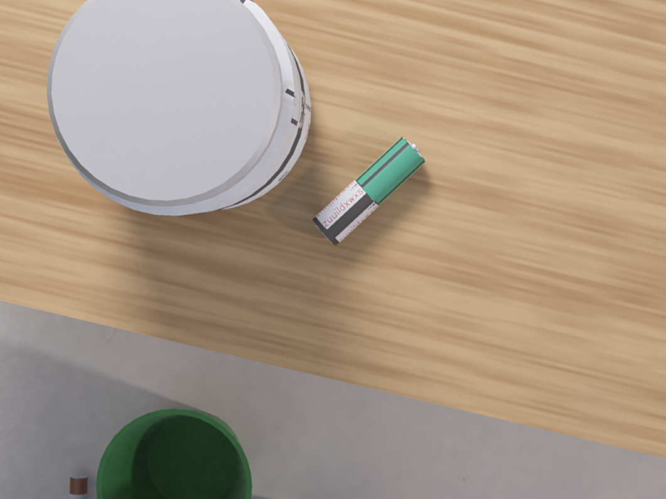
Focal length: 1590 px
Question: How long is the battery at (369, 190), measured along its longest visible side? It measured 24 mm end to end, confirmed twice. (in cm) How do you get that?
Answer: True span = 2.4 cm (given)
There's nothing to calculate: the length is 2.4 cm.
